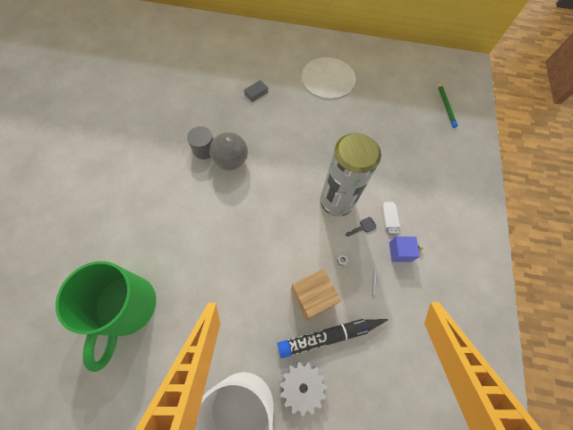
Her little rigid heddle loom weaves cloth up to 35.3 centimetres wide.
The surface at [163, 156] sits 48.9 centimetres from the camera.
